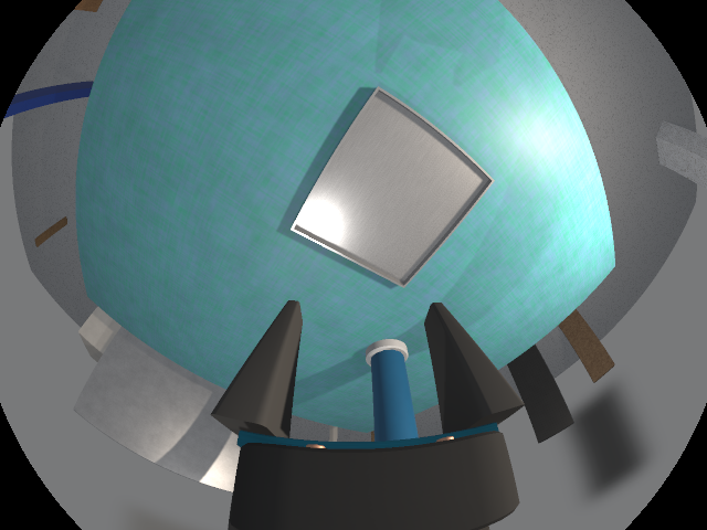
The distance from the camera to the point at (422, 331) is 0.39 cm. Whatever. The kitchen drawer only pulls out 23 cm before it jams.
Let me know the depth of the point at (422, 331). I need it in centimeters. 0.39 cm can't be right. It looks like about 44.5 cm.
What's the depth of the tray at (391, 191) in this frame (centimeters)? 29 cm.
